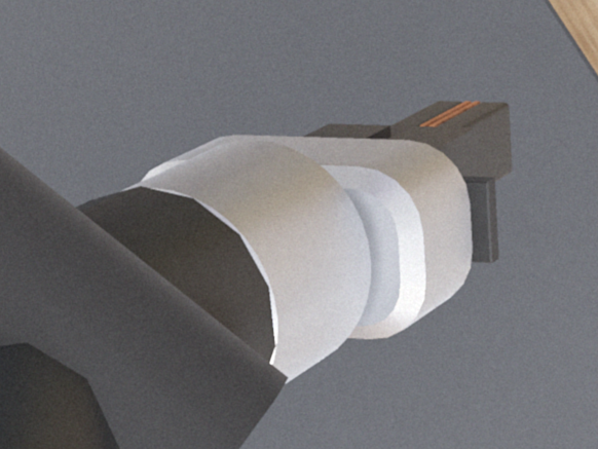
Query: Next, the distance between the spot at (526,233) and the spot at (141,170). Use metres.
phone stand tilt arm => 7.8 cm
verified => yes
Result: 0.164 meters
